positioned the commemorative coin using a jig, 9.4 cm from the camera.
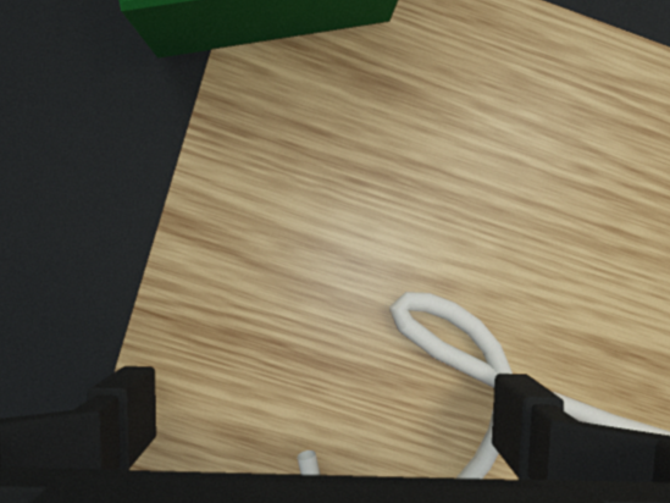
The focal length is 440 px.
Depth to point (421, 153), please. 12.4 cm
